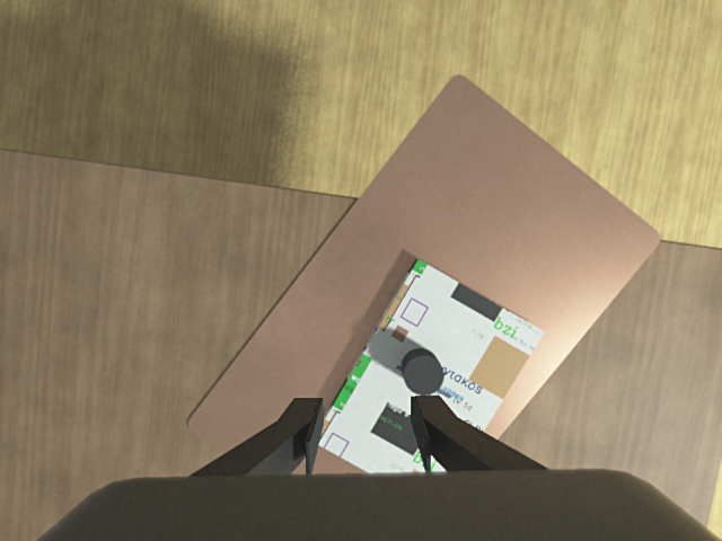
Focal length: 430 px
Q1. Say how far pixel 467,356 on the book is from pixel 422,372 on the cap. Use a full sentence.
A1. A string stretched from pixel 467,356 on the book to pixel 422,372 on the cap would measure 0.058 meters.

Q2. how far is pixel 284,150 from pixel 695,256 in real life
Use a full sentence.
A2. The straight-line distance between pixel 695,256 and pixel 284,150 is 0.891 meters.

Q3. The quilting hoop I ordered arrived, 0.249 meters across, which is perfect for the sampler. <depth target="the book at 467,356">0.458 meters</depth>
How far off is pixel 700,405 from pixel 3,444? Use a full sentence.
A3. The vector from pixel 3,444 to pixel 700,405 has a length of 0.771 meters.

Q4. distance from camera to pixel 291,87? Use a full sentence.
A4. The camera sees pixel 291,87 at a depth of 1.123 meters.

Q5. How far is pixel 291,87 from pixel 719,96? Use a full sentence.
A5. Going straight from pixel 291,87 to pixel 719,96 covers 1.101 meters.

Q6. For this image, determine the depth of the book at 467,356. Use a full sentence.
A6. The distance from the camera to the book at 467,356 is 0.458 meters.

